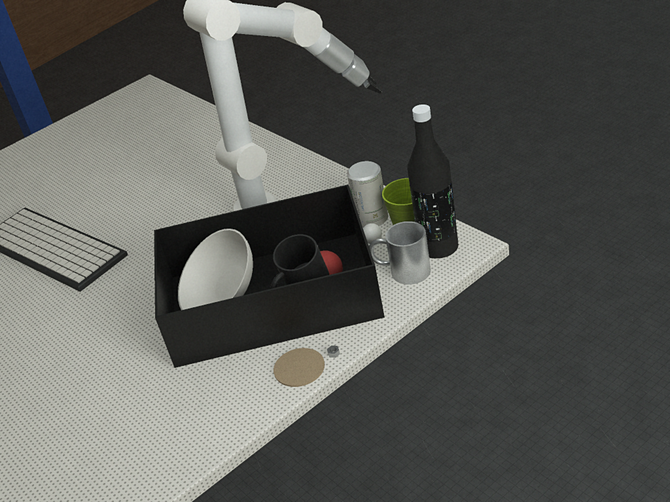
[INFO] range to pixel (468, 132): 3.57 m.
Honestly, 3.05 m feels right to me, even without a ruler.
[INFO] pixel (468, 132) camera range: 3.57 m.
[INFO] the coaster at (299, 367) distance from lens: 1.57 m.
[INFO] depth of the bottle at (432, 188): 1.64 m.
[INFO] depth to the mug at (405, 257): 1.66 m.
